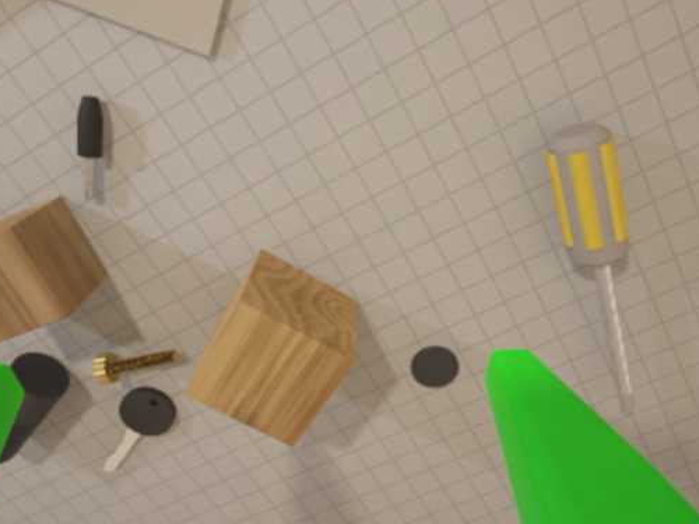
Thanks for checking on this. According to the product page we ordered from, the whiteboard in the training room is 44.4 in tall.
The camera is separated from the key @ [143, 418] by 11 in.
